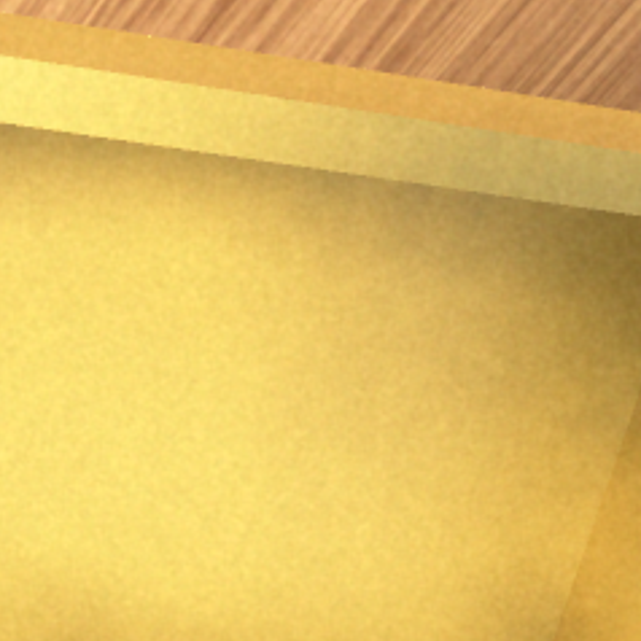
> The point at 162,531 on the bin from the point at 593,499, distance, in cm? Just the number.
7.8
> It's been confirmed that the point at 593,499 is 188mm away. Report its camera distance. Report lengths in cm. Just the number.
18.8
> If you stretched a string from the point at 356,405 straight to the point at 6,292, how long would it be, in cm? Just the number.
6.1
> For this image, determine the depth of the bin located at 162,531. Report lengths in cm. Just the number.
17.7
